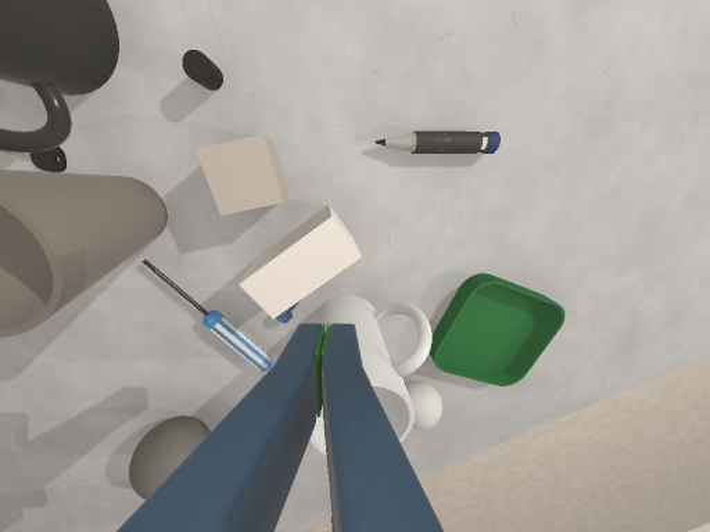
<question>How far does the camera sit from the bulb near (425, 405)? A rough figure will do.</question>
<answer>27 cm</answer>
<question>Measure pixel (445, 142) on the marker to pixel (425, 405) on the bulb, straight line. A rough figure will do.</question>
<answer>24 cm</answer>
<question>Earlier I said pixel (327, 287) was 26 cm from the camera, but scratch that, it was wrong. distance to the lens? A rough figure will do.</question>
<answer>25 cm</answer>
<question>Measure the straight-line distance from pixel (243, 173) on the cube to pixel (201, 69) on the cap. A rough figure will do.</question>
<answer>6 cm</answer>
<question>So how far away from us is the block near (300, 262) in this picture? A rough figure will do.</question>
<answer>19 cm</answer>
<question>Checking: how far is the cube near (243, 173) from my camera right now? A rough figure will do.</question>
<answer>17 cm</answer>
